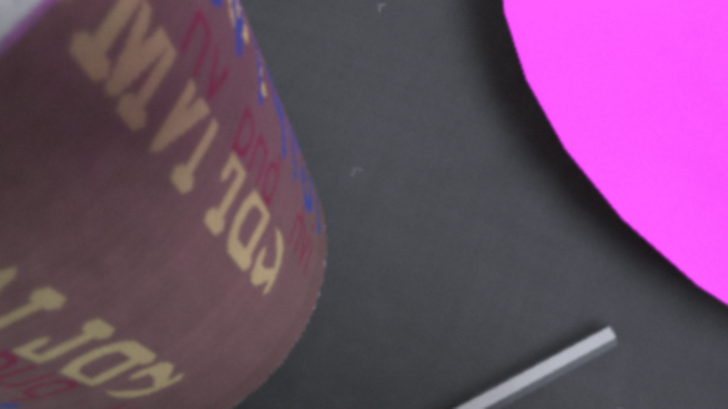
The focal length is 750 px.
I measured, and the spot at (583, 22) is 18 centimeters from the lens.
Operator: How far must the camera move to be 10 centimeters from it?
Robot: Going by the figure you gave, it's 8 centimeters.
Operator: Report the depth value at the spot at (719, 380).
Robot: That's 15.7 centimeters.
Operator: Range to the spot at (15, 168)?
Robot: It's 7.4 centimeters away.
